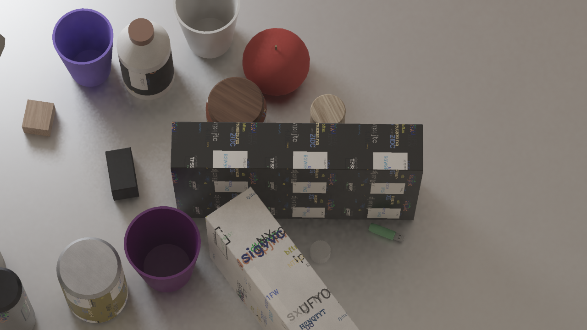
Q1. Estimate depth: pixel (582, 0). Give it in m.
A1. 2.45

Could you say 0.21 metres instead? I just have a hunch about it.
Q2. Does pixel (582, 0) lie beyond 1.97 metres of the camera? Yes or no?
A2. yes

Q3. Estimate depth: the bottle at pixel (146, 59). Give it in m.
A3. 2.3

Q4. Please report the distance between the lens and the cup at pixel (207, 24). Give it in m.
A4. 2.43

